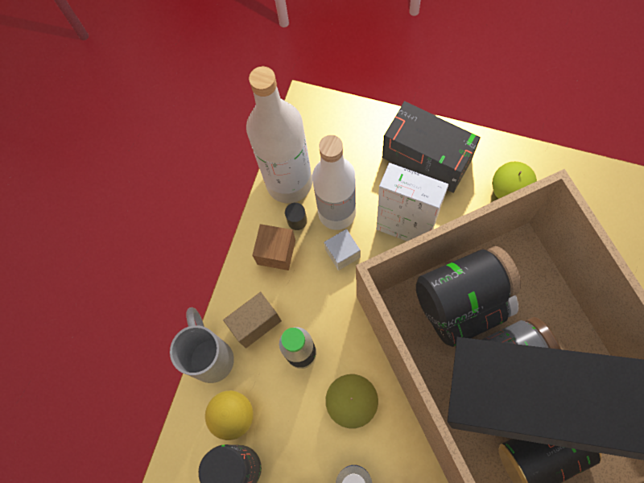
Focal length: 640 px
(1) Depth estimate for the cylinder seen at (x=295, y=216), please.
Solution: 96.4 cm.
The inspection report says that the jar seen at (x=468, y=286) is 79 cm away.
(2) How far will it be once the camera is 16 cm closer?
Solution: 63 cm.
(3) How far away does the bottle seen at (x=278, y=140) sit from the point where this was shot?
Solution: 82.9 cm.
